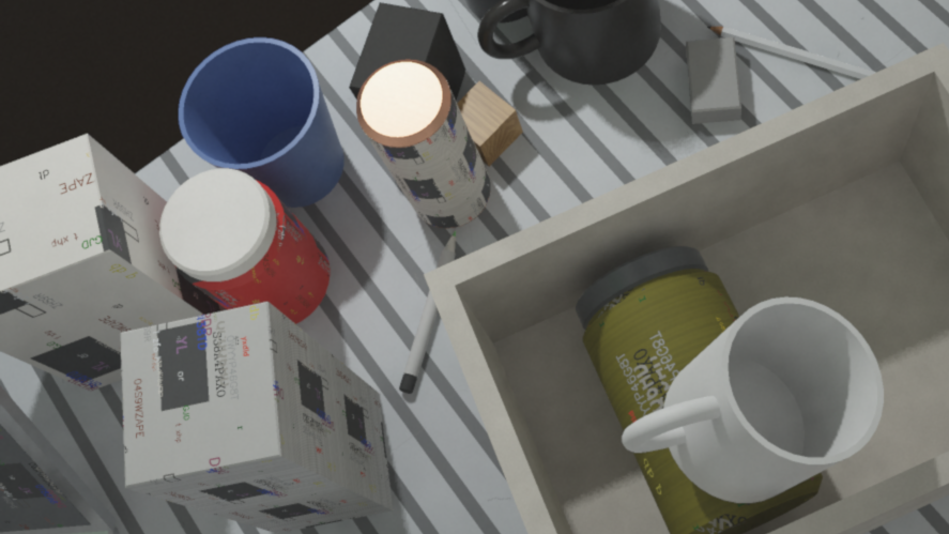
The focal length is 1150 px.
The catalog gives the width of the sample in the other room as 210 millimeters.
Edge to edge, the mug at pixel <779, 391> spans 72 millimeters.
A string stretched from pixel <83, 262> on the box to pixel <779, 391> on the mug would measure 359 millimeters.
